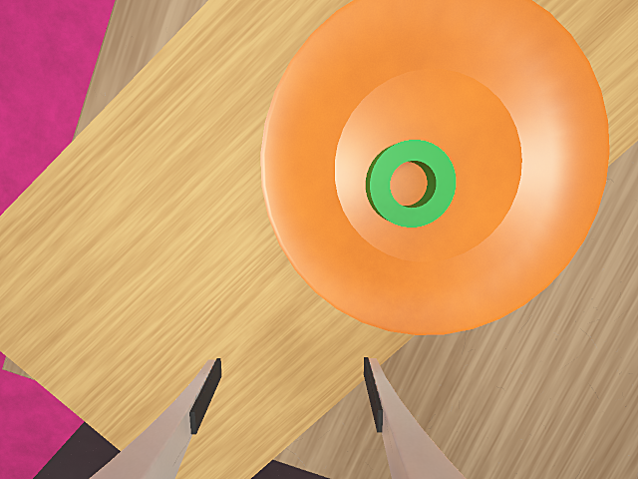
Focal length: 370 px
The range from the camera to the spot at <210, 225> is 0.274 m.
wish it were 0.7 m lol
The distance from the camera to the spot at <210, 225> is 0.274 m.
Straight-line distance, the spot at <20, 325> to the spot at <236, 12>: 0.28 m.
